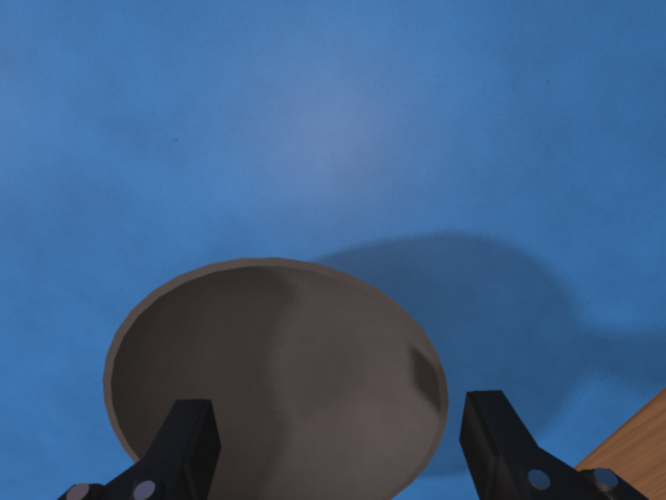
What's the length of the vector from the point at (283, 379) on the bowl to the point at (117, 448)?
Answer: It comes to 9.9 cm.
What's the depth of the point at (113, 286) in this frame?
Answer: The depth is 16.6 cm.
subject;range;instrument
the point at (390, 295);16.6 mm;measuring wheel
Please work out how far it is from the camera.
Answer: About 16.6 cm, going by the photo. Is 16.6 mm a typo?
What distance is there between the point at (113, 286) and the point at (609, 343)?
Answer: I'd say 21.3 cm.
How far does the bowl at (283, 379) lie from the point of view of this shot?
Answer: I'd say 17.8 cm.
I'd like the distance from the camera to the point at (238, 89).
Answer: Its depth is about 13.7 cm.
